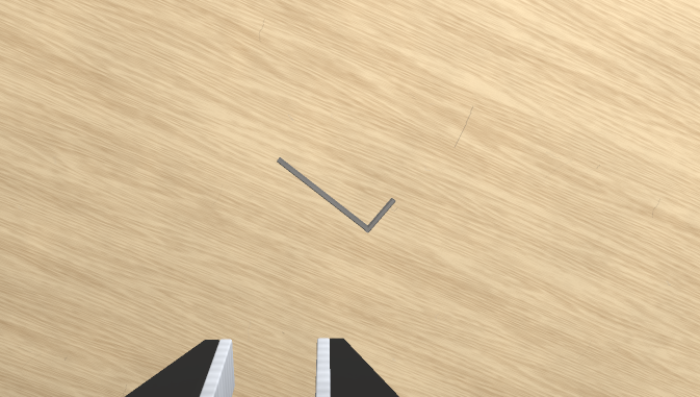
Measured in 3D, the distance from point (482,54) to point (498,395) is 0.262 metres.
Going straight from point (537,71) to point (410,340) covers 0.216 metres.
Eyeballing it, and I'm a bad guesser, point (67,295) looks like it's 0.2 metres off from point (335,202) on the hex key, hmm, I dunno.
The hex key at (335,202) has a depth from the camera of 0.408 metres.
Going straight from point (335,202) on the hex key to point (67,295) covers 0.219 metres.
